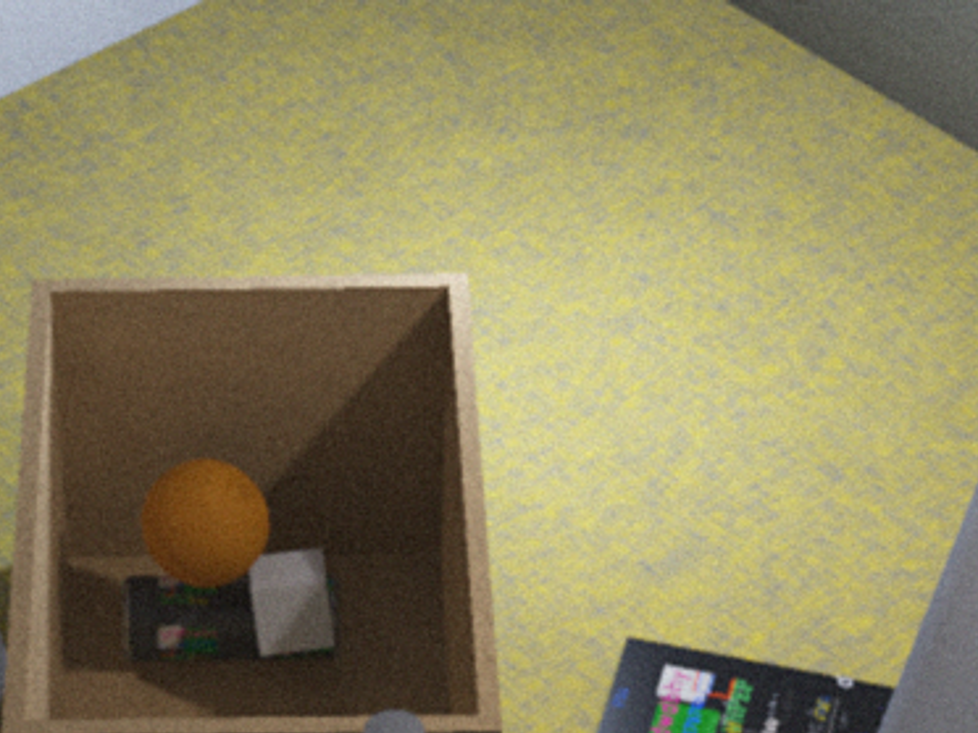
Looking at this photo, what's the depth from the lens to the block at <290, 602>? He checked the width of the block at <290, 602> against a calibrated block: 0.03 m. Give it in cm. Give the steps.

Real span ≈ 3.0 cm, as given
Edges: (253, 606), (326, 597)
Apparent span = √((326 − 253)² + (606 − 597)²) = 74 px
Focal length ≈ 3510 px
Distance from the camera = focal length × real span ÷ apparent span = 3510 × 3.0 ÷ 74 = 142.3 cm
